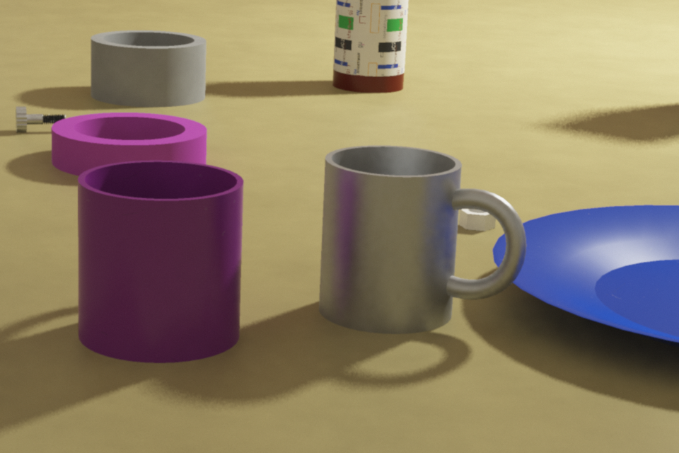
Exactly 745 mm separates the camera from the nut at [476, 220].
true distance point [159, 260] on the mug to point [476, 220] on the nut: 240 mm
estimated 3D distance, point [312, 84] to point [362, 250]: 529 mm
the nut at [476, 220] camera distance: 745 mm
